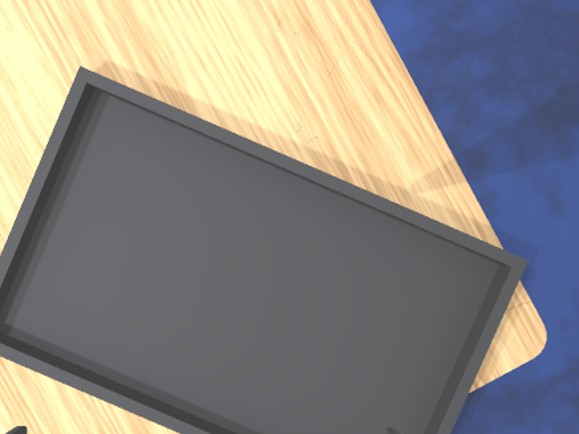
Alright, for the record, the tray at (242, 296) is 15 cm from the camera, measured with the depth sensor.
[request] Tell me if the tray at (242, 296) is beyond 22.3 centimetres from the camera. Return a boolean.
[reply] False
